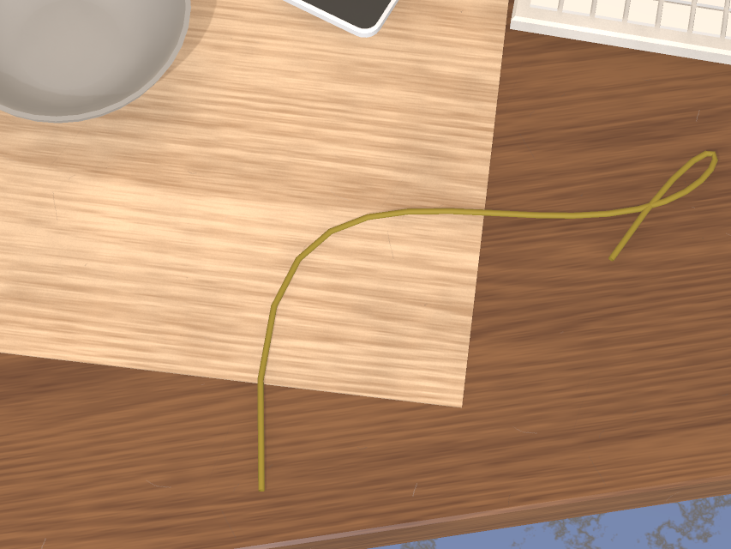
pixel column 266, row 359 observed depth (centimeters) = 132
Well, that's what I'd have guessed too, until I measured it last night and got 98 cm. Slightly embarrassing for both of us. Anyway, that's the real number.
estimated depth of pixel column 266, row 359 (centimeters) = 98
